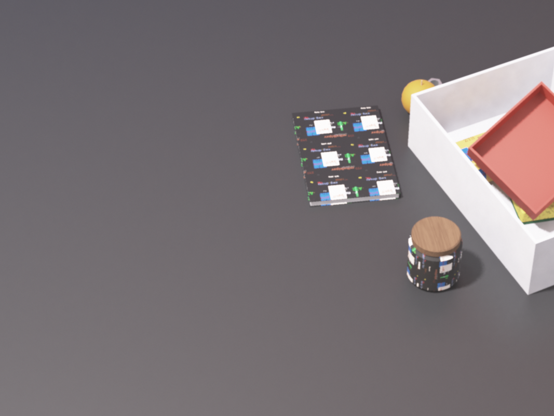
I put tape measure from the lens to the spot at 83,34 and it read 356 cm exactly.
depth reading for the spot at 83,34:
356 cm
